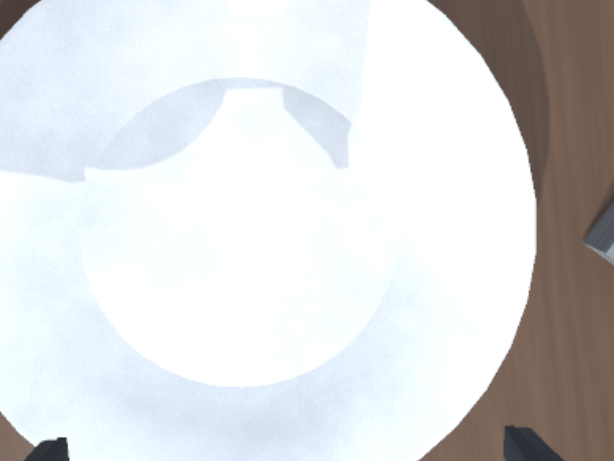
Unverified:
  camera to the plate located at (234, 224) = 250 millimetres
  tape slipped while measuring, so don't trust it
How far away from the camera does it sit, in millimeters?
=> Around 255 millimetres
